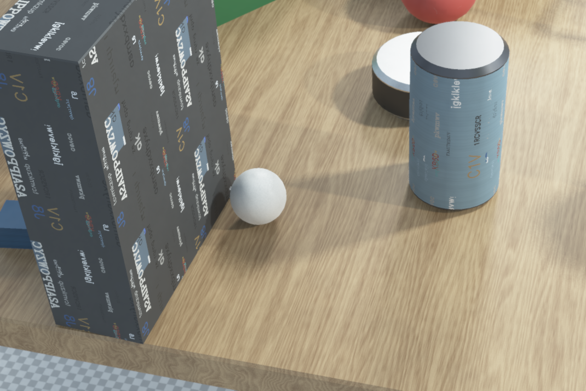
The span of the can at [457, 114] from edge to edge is 6.4 centimeters.
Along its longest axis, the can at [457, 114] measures 13.3 centimeters.
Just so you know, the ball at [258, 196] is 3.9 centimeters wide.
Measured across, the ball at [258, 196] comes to 3.9 centimeters.
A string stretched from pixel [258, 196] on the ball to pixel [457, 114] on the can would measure 14.8 centimeters.
